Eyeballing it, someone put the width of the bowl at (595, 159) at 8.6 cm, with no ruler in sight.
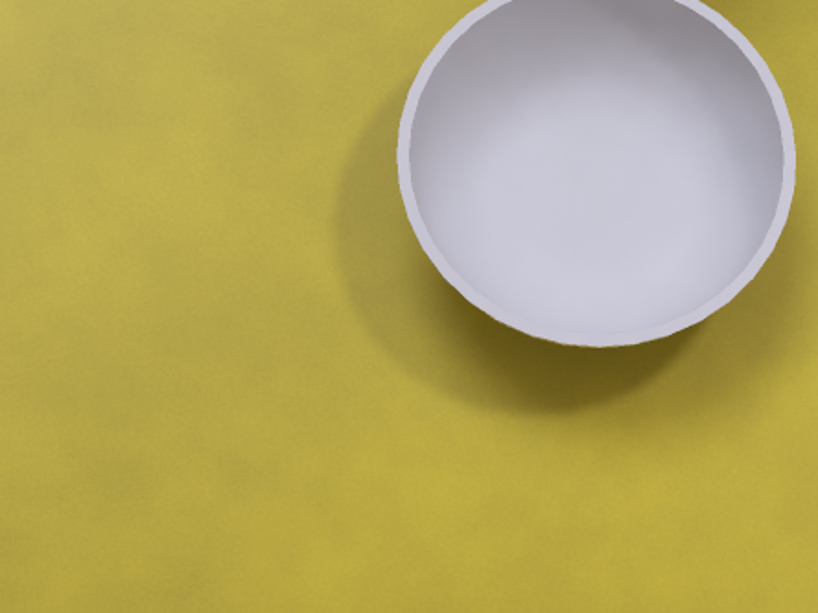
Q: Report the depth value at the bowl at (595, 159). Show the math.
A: Real size ≈ 9.8 cm
Opposite edges: (459, 21), (734, 296)
Size in pixels = √((734 − 459)² + (296 − 21)²) = 389 px
Focal length ≈ 3510 px
Depth = focal length × real size / size in pixels = 3510 × 9.8 / 389 = 88.4 cm
